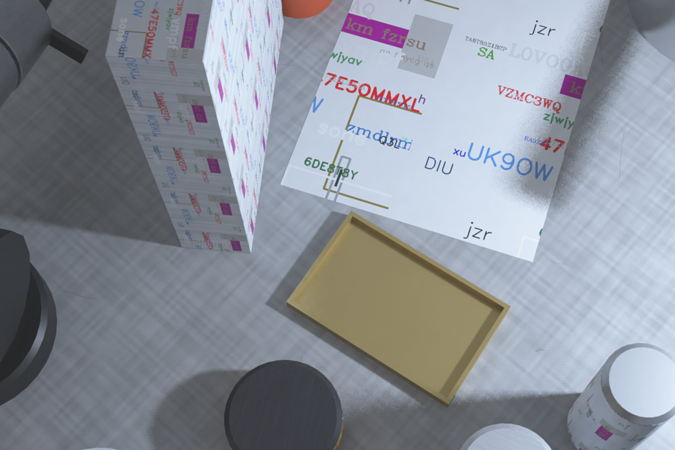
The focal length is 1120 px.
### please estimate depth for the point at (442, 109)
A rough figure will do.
Somewhere near 0.93 metres.

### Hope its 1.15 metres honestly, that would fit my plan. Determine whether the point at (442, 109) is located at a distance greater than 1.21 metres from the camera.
no

